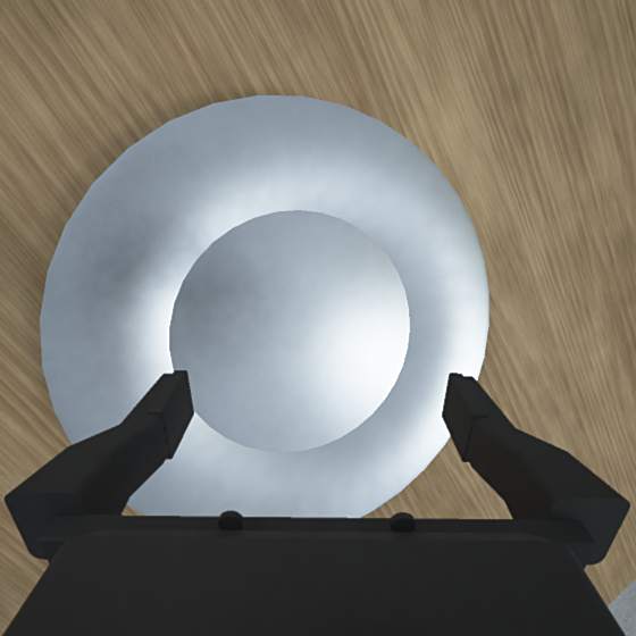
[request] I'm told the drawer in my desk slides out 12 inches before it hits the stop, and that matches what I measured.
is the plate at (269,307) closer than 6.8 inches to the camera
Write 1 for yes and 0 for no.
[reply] 0
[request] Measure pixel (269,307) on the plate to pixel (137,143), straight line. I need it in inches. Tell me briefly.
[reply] 3.9 inches
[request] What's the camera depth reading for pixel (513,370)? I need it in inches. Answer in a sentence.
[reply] It's roughly 11 inches from the lens.
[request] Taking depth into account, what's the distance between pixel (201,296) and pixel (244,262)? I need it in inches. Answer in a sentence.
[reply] It comes to 1.2 inches.
